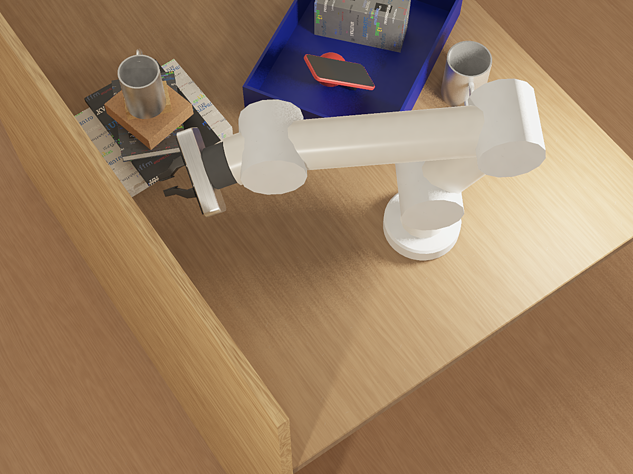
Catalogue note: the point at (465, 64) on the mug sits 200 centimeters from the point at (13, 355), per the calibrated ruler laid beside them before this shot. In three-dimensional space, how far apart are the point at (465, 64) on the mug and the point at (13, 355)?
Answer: 200 centimeters
